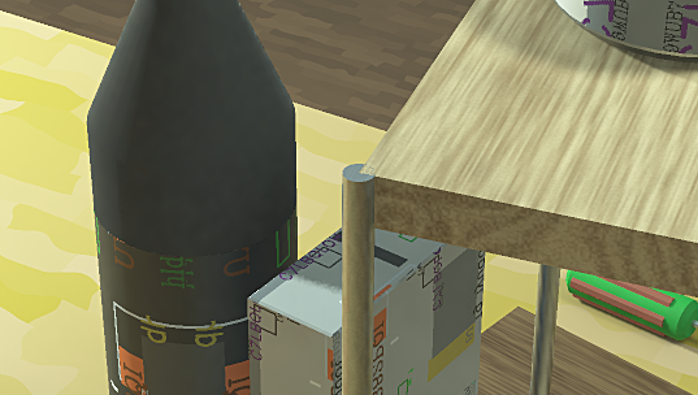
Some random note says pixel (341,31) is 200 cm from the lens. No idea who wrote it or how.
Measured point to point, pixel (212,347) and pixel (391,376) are 7.9 cm apart.
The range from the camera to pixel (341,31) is 245.8 cm.
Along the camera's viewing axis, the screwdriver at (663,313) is 90.8 cm out.
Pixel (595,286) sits 92.6 cm from the camera.
